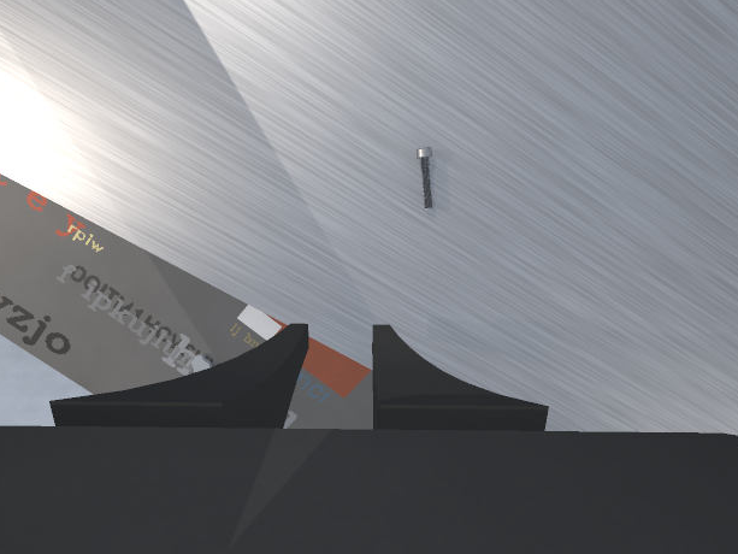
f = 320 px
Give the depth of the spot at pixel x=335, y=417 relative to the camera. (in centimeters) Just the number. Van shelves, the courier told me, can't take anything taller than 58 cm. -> 16.8
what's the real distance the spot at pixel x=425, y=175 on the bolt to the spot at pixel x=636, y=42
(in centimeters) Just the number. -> 9.3
